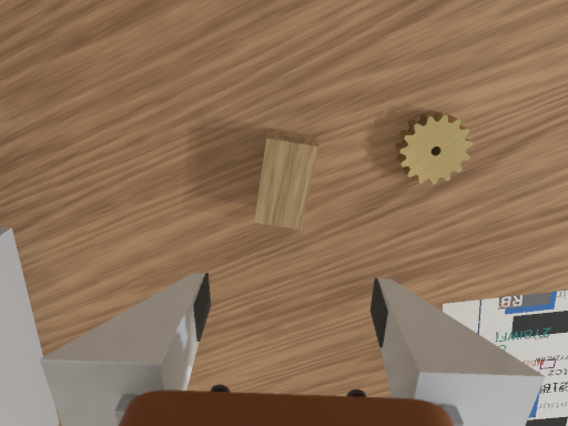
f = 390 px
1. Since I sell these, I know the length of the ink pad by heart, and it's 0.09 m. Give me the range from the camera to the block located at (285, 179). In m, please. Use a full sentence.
The range from the camera to the block located at (285, 179) is 0.24 m.
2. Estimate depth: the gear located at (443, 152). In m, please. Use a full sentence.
The scene depth at the gear located at (443, 152) is 0.245 m.
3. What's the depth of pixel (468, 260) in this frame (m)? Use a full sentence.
Relative to the camera, pixel (468, 260) sits at a depth of 0.293 m.
